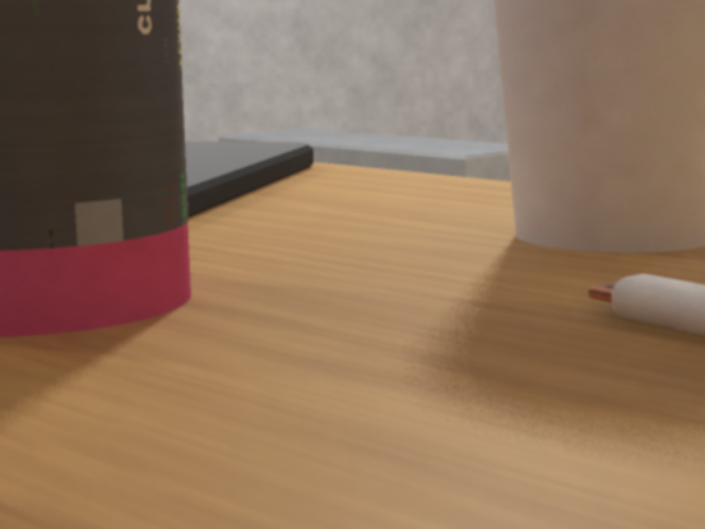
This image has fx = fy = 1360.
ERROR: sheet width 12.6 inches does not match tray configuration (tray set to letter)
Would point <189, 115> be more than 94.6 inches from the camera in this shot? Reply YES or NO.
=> YES
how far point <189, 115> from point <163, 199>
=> Approximately 106 inches.
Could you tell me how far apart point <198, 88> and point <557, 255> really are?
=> 104.4 inches
